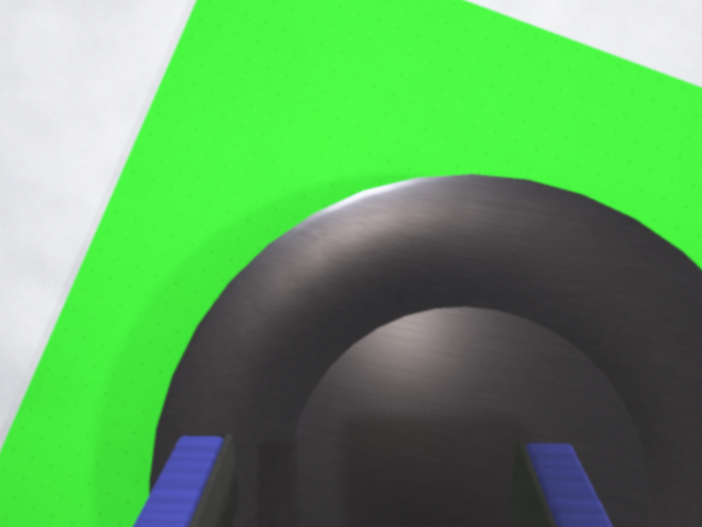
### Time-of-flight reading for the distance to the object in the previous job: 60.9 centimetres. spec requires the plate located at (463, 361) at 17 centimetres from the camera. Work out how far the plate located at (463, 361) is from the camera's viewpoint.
22 centimetres

